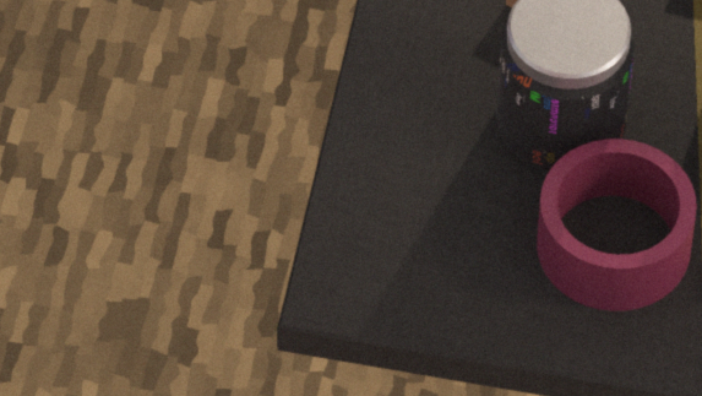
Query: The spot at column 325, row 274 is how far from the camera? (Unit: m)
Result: 2.61
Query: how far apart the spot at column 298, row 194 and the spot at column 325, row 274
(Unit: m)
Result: 1
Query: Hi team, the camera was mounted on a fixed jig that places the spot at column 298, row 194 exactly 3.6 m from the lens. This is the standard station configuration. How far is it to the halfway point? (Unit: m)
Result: 1.8
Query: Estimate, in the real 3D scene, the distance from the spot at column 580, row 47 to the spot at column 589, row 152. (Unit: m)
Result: 0.07
